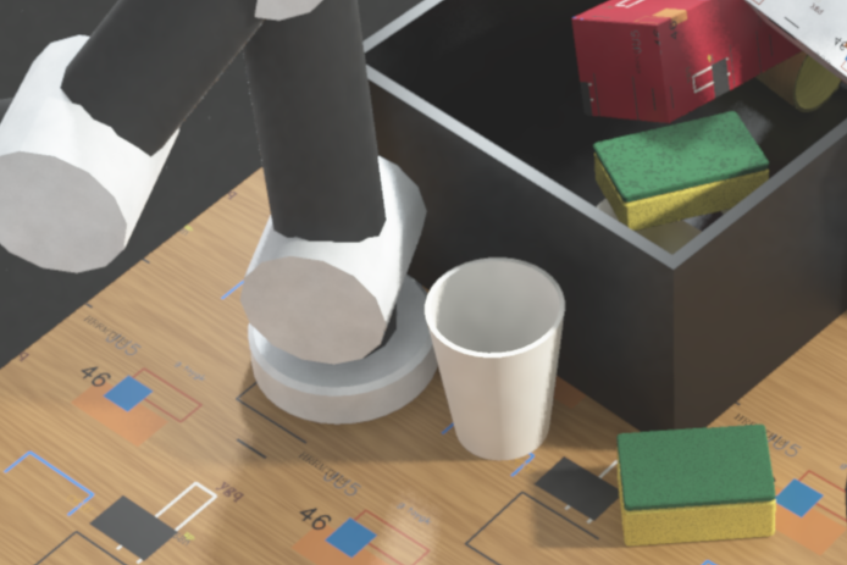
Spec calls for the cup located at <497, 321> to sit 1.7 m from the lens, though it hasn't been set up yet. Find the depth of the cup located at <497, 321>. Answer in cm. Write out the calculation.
True size ≈ 13.1 cm
Endpoints: (482, 259), (530, 451)
Apparent size = √((530 - 482)² + (451 - 259)²) = 198 px
Focal length ≈ 2970 px
Distance from the camera = focal length · true size / apparent size = 2970 · 13.1 / 198 = 196.5 cm
